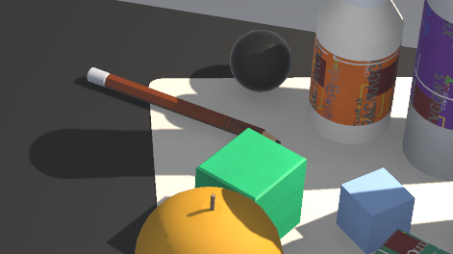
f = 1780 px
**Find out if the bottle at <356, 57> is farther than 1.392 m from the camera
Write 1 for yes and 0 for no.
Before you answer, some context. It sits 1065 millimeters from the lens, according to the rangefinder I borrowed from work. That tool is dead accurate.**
0

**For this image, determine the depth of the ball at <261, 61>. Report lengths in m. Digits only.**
1.117

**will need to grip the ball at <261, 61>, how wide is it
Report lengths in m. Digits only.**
0.039

